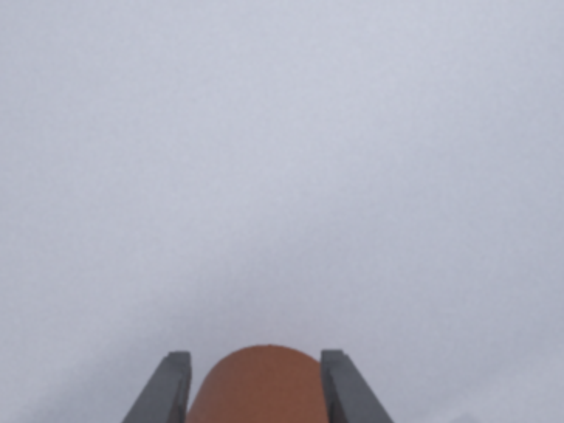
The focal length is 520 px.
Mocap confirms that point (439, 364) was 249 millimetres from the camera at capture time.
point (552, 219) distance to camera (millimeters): 232
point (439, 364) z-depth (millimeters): 249
